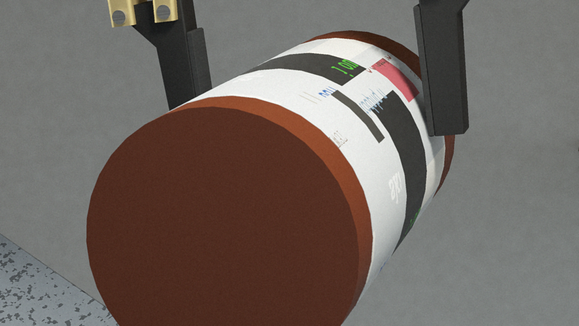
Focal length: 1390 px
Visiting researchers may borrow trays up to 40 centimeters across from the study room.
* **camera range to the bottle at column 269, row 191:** 33 centimeters
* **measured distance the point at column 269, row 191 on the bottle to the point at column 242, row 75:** 6.3 centimeters
